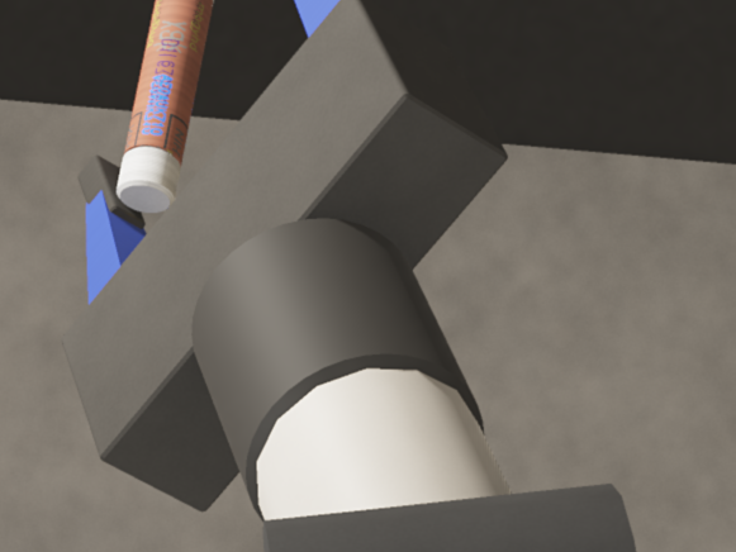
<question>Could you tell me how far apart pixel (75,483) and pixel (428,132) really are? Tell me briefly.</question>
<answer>Looks like 118 cm.</answer>
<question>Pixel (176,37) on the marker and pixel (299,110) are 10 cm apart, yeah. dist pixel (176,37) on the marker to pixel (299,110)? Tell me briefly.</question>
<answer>10 cm, going by the figure you gave.</answer>
